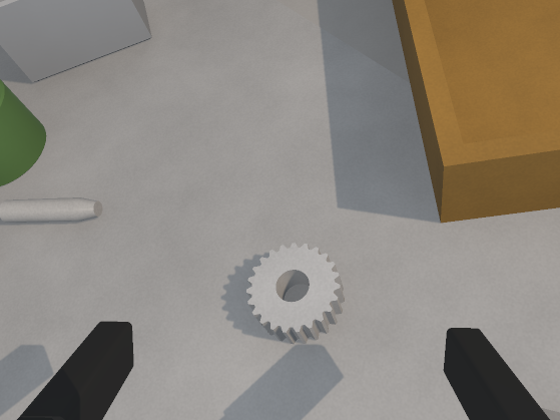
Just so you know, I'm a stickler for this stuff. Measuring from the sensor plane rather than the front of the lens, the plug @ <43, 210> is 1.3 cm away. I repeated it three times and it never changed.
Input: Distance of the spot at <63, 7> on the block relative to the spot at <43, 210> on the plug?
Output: about 8.5 cm
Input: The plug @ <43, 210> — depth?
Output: About 18.4 cm, going by the photo. Is 1.3 cm a typo?
